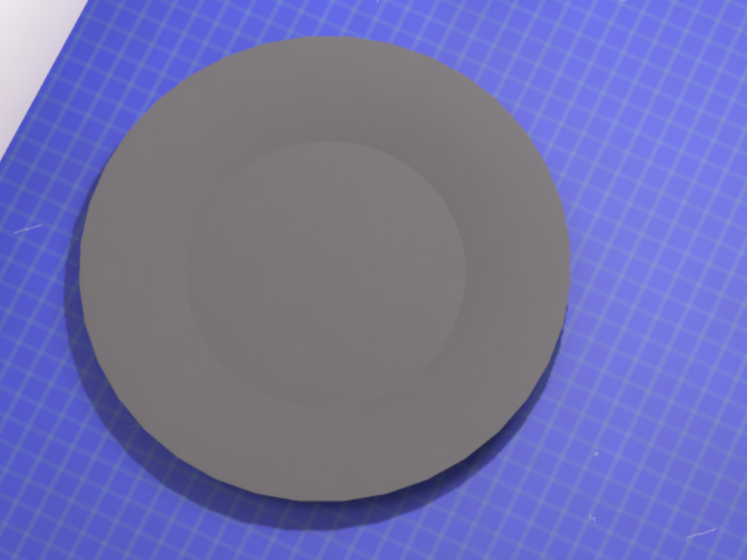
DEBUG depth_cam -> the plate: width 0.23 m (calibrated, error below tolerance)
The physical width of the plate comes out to 0.23 m.
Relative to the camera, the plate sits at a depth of 1.65 m.
